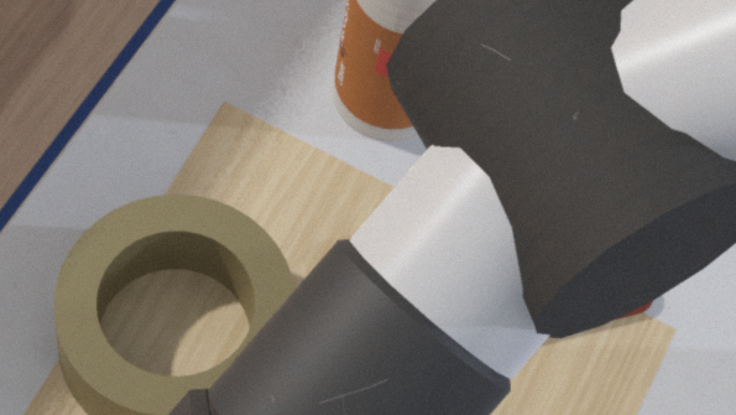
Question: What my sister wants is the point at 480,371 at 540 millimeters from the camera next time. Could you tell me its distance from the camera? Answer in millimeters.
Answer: Around 601 millimeters.

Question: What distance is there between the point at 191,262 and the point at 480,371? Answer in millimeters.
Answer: Around 469 millimeters.

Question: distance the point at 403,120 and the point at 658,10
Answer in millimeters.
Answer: Around 501 millimeters.

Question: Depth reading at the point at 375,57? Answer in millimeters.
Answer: Around 1030 millimeters.

